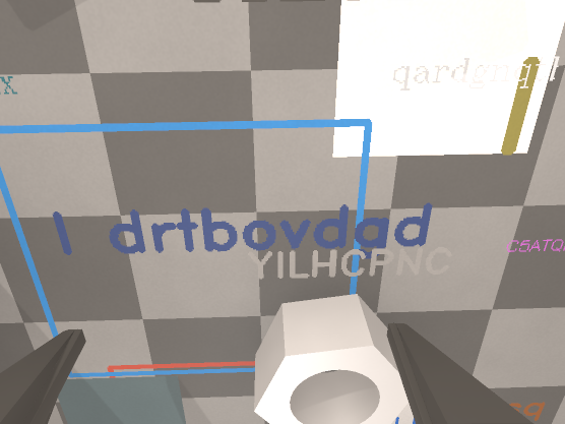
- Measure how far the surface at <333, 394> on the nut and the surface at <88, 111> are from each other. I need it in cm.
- 10.6 cm
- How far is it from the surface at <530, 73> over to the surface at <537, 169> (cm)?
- 2.5 cm
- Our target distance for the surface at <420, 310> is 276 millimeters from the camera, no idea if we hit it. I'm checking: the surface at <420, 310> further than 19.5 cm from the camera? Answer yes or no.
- No
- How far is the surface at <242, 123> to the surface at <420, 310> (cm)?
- 7.7 cm
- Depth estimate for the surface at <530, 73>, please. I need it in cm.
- 9.3 cm
